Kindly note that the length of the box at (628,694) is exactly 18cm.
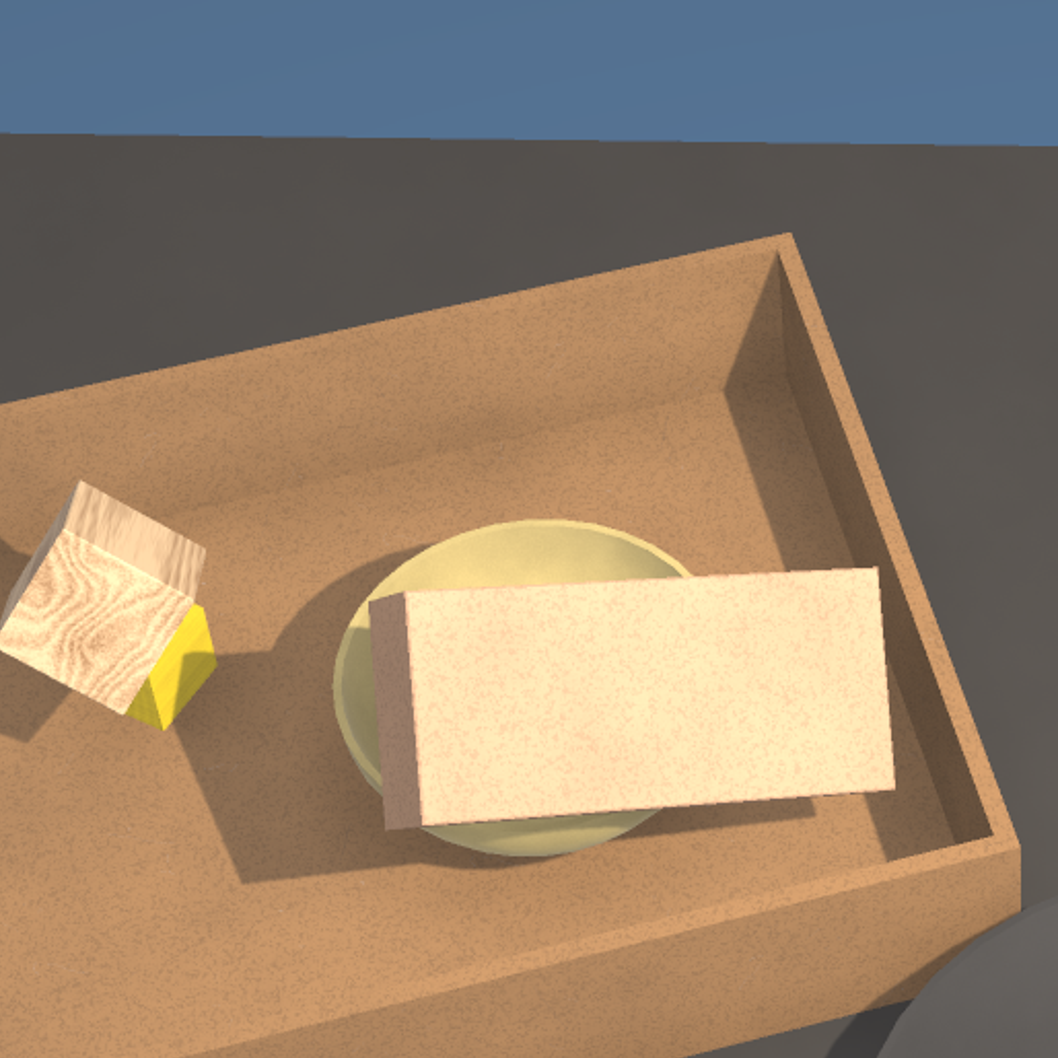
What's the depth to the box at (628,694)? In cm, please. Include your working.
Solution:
True size ≈ 18.0 cm (from the question)
Opposite edges: (378, 712), (885, 673)
Size in pixels = √((885 - 378)² + (712 - 673)²) = 508 px
Focal length ≈ 4150 px
Distance = focal length · true size / size in pixels = 4150 · 18.0 / 508 = 147.0 cm
